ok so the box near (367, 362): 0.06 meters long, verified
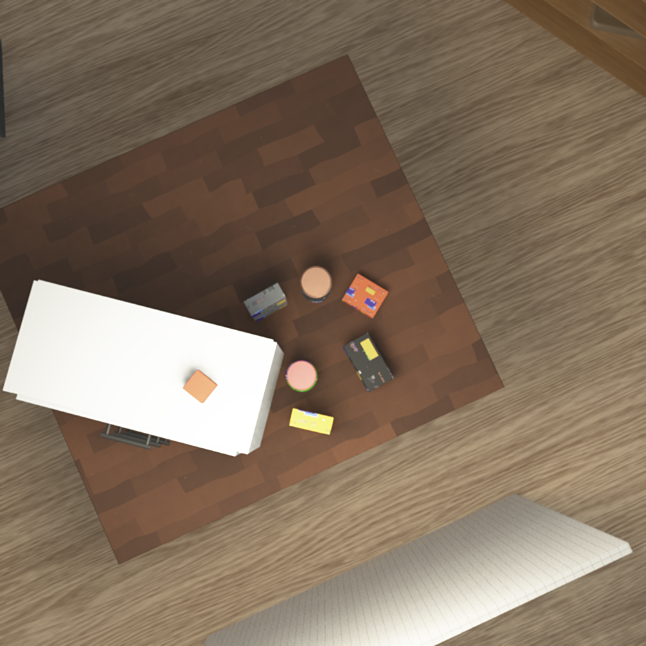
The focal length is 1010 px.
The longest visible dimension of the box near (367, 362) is 0.06 meters.
